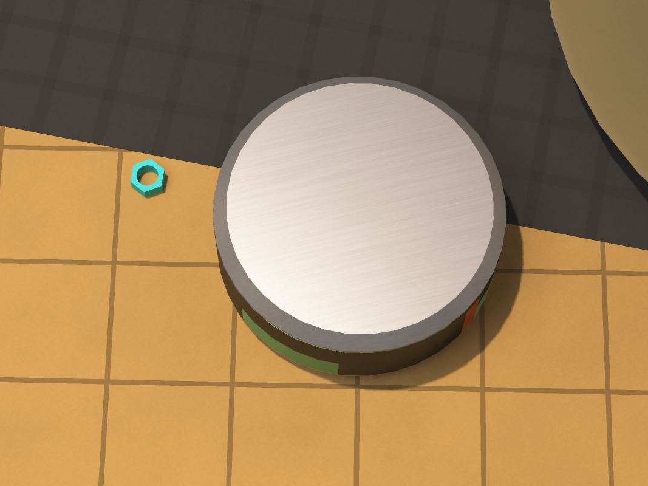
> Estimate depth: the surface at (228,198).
51.5 cm
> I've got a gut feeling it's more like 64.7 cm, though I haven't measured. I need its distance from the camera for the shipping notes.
51.5 cm
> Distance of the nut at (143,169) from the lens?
55.3 cm
